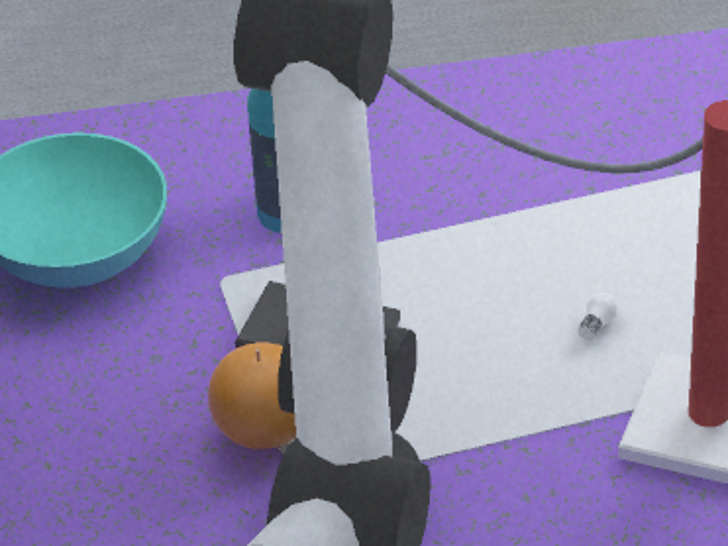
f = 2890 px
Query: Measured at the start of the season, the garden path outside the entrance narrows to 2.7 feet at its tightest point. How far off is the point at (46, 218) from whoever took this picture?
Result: 7.3 feet.
